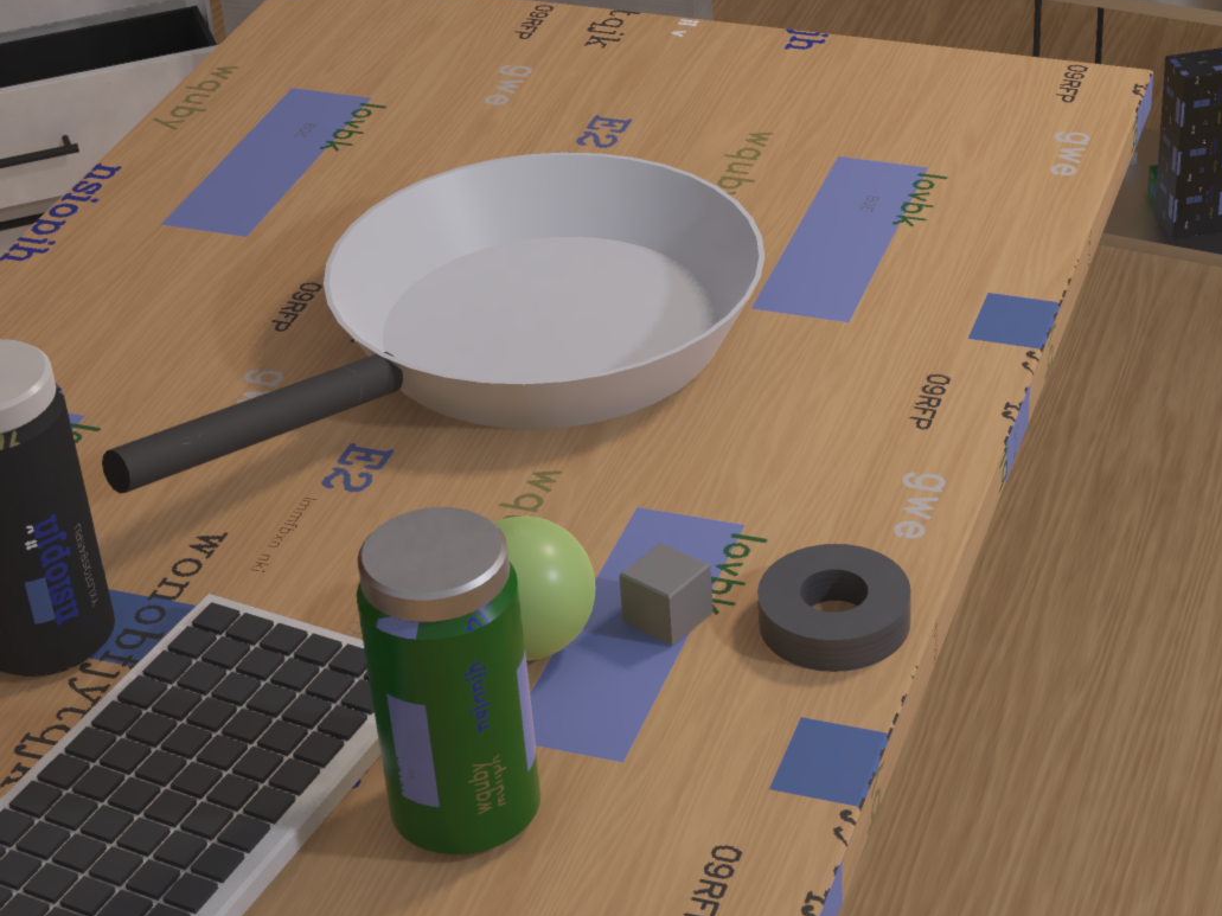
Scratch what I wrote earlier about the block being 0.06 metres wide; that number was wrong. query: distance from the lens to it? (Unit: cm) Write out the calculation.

True span ~ 4.7 cm
Edge pixels: (623, 572), (709, 614)
Apparent span = sqrt((709 - 623)**2 + (614 - 572)**2) = 96 px
Focal length ~ 2560 px
Depth = focal length * true span / apparent span = 2560 * 4.7 / 96 = 125.3 cm
